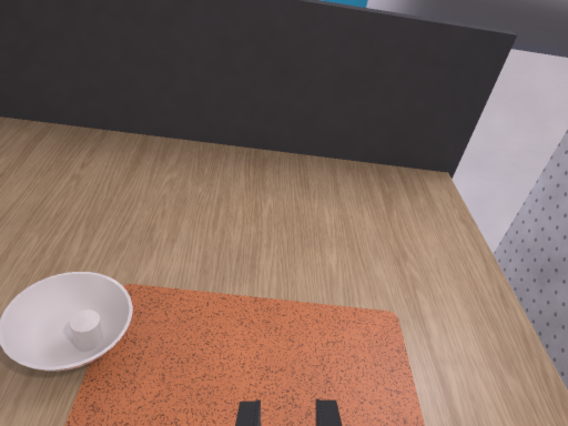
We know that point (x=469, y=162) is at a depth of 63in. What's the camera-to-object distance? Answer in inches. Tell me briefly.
It's 63in away.

